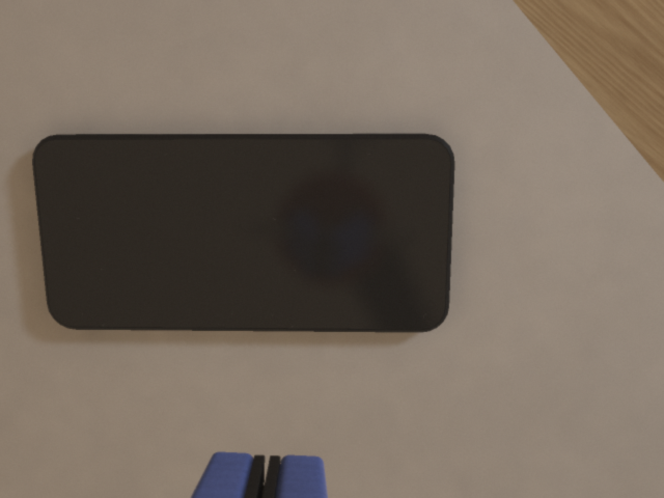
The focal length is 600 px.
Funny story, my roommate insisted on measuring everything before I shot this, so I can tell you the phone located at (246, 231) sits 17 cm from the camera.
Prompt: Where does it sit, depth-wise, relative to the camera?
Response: It's 17 cm away.

